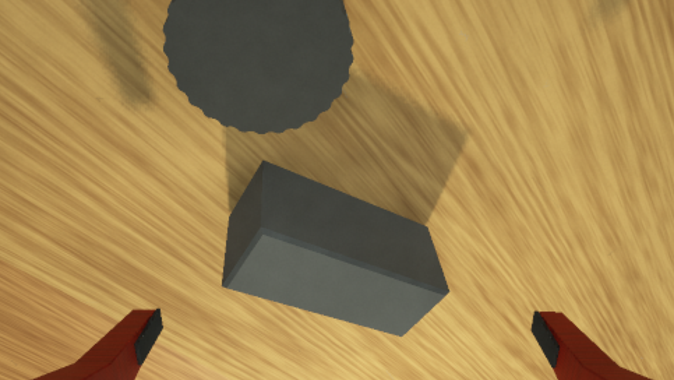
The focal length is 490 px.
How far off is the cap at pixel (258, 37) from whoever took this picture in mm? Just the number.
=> 103
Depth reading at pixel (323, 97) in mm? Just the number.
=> 113
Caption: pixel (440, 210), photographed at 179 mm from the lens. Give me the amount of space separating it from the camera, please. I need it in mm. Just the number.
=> 179
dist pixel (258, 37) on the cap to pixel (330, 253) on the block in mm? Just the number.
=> 64
